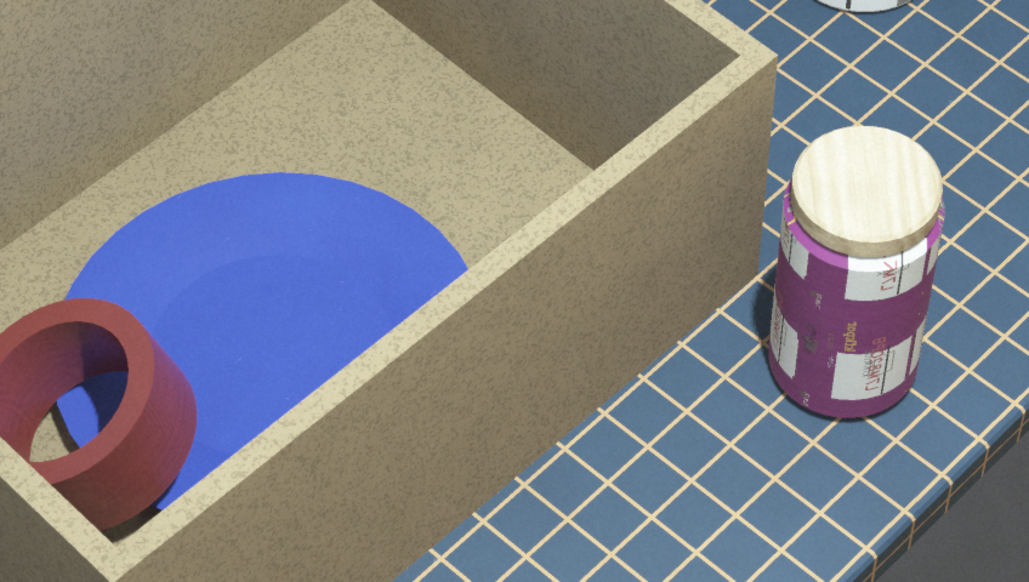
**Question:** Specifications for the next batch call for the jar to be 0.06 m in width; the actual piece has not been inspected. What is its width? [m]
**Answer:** 0.07

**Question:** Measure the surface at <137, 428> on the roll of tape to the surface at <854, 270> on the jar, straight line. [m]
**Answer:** 0.34

